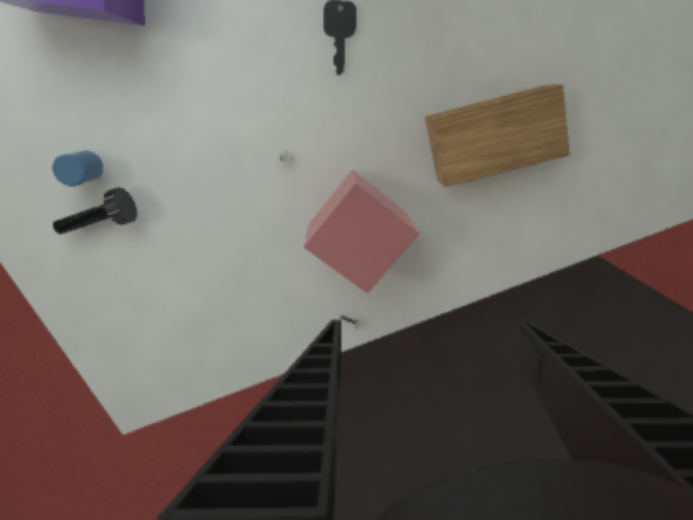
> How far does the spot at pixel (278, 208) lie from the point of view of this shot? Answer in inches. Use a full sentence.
The spot at pixel (278, 208) sits 14.2 inches from the camera.
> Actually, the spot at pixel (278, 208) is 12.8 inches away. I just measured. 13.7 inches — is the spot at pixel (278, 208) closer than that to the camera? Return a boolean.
True
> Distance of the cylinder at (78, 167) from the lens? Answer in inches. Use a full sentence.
The distance between the lens and the cylinder at (78, 167) is 11.3 inches.
